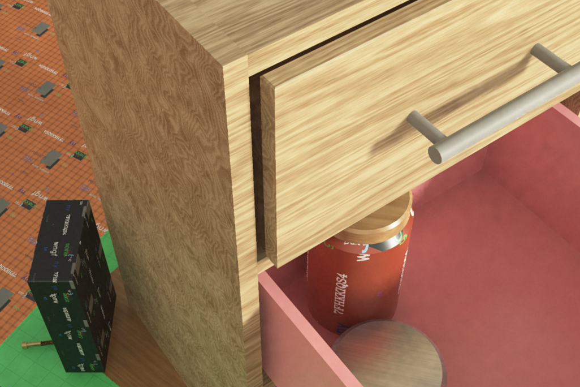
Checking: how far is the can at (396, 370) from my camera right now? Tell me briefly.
58.2 centimeters from the camera.

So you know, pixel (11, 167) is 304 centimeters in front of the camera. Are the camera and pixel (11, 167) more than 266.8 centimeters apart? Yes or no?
yes

